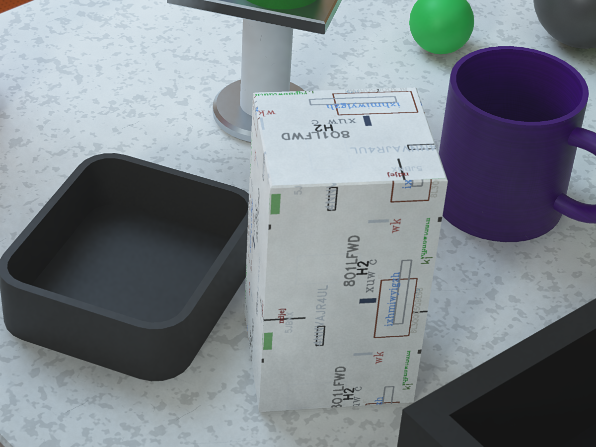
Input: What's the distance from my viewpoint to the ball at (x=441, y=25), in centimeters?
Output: About 84.9 cm
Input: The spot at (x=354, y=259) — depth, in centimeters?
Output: About 58.8 cm
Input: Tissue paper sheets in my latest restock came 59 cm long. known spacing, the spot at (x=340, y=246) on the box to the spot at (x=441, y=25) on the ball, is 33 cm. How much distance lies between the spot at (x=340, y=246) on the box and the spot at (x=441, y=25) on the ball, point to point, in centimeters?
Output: 33 cm
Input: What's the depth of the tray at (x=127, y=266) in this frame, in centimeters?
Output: About 76.8 cm
